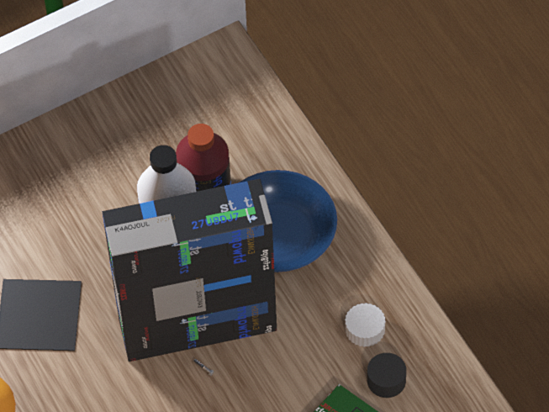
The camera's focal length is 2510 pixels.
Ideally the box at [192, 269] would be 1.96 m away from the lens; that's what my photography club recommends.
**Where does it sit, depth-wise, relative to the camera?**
2.74 m

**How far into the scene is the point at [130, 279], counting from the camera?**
2.73 m

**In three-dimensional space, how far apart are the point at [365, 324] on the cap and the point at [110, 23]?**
0.48 m

